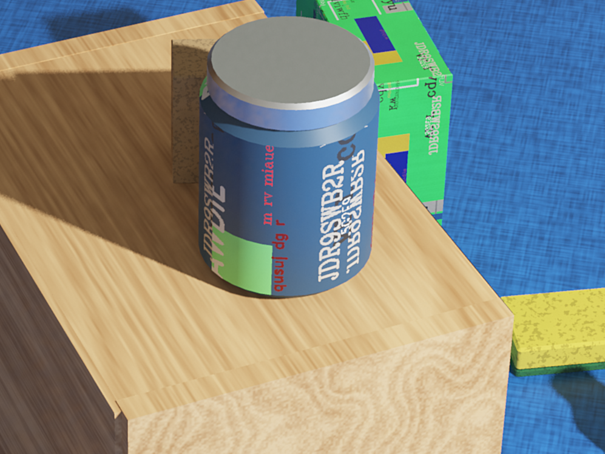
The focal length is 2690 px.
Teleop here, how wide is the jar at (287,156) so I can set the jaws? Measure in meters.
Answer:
about 0.08 m
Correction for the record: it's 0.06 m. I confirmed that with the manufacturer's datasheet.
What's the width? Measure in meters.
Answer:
0.06 m
